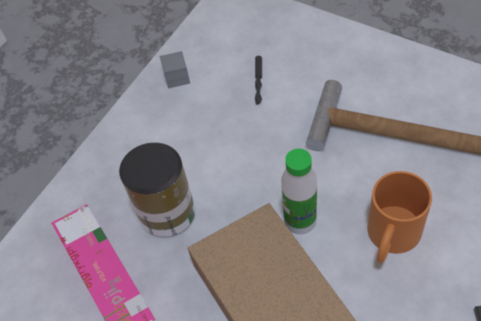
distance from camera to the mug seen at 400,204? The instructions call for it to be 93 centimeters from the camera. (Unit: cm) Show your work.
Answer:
Physical size ≈ 10.3 cm
Opposite edges: (393, 253), (405, 171)
Size in the image = √((405 − 393)² + (253 − 171)²) = 83 px
Focal length ≈ 650 px
Depth = focal length × physical size ÷ size in the image = 650 × 10.3 ÷ 83 = 80.7 cm
